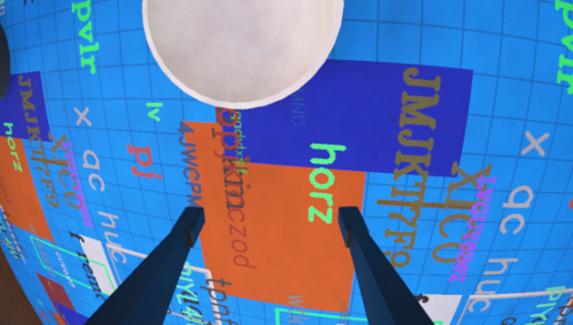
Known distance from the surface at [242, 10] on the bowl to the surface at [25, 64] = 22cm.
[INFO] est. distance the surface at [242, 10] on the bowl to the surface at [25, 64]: 22cm
